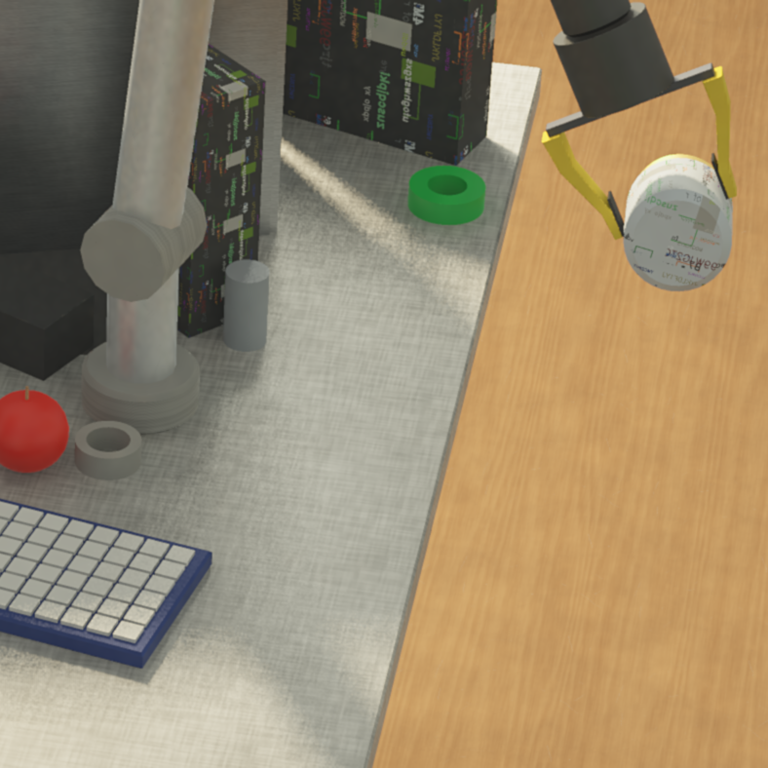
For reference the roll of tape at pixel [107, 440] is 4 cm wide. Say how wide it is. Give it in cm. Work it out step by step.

Real span ≈ 4.0 cm (from the question)
There's nothing to calculate: the width is 4.0 cm.
